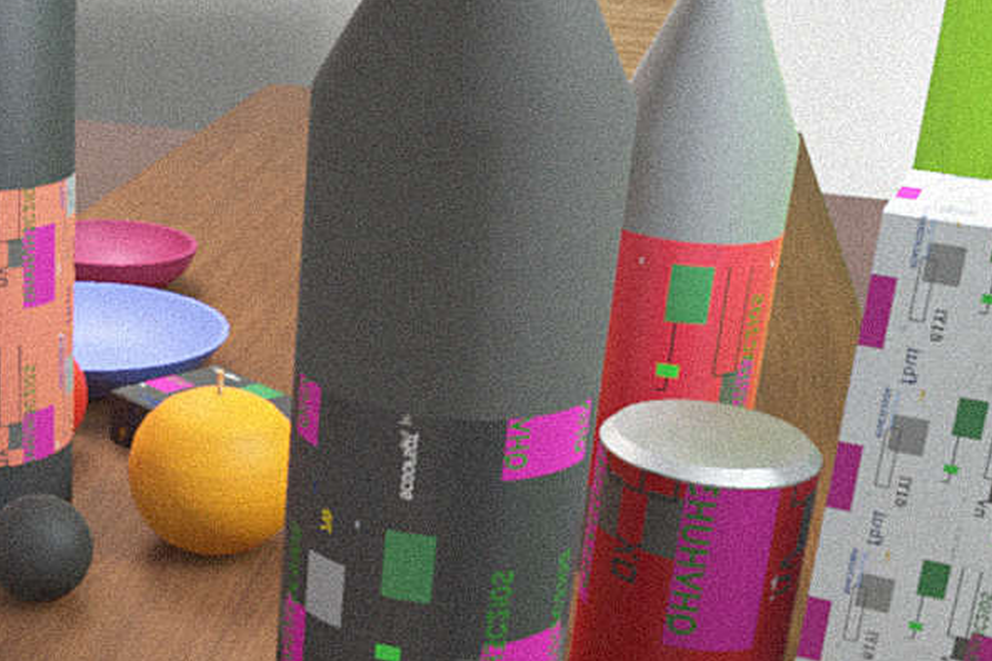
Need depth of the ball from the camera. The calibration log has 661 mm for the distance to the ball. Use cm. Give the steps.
Depth ≈ 66.1 cm (as stated)
Answer: 66.1 cm
